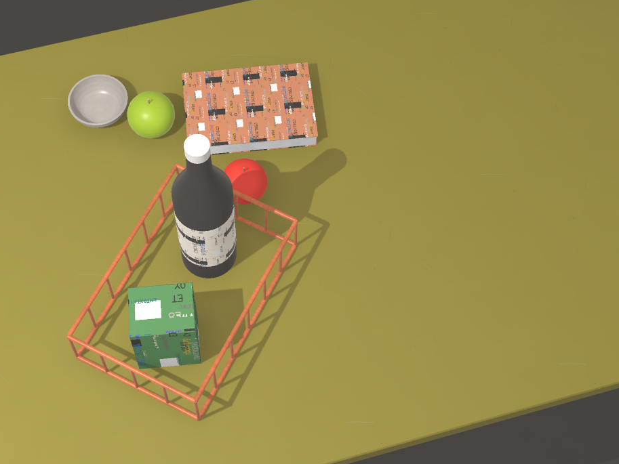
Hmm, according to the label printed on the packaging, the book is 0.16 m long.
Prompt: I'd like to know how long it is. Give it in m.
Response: 0.16 m

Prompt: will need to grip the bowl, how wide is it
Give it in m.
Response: 0.07 m

